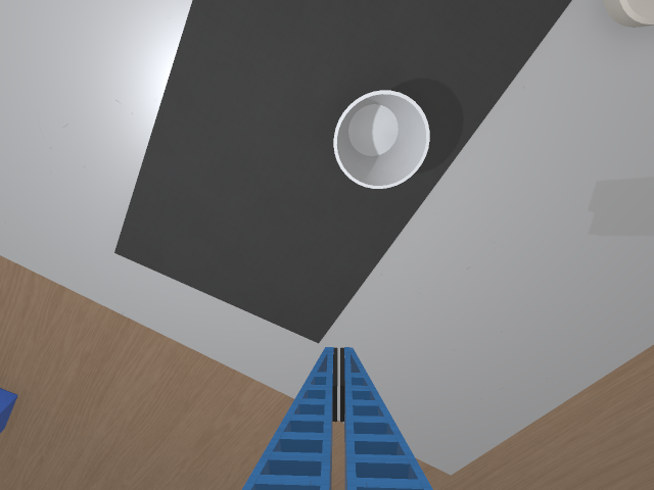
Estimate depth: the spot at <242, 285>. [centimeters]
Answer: It's 46.8 cm away.
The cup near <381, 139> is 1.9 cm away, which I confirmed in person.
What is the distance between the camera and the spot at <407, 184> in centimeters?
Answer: Maybe 39.7 cm.
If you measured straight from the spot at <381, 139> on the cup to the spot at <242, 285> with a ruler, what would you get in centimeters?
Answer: Roughly 26.7 cm in a straight line.
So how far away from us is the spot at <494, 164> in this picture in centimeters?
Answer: The depth is 38.7 cm.
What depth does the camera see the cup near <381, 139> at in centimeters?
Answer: It looks closer to 37.1 cm, so I'd double-check that 1.9 cm.
